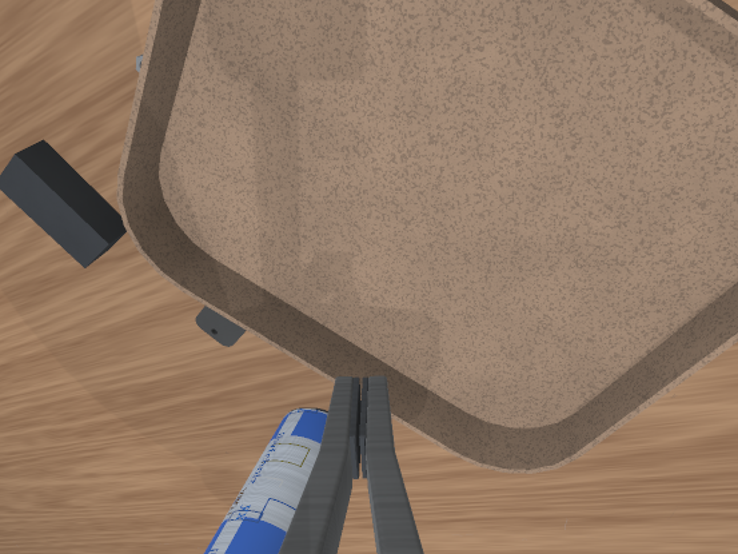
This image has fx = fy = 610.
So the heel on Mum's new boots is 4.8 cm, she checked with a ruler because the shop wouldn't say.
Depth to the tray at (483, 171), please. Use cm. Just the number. 24.9
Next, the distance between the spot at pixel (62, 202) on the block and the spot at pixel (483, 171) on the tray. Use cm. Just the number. 21.2
